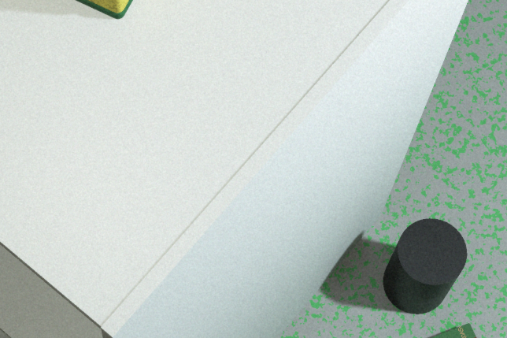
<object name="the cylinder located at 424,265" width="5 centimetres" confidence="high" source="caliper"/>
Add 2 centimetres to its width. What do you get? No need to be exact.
7 centimetres.
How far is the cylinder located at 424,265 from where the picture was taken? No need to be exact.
~115 centimetres.
